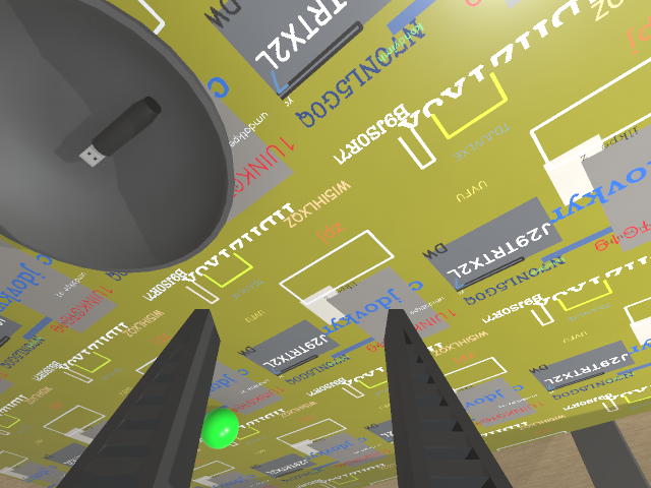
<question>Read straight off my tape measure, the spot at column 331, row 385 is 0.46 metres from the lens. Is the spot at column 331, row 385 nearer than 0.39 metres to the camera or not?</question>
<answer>no</answer>
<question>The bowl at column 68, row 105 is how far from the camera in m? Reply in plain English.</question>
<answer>0.24 metres from the camera.</answer>
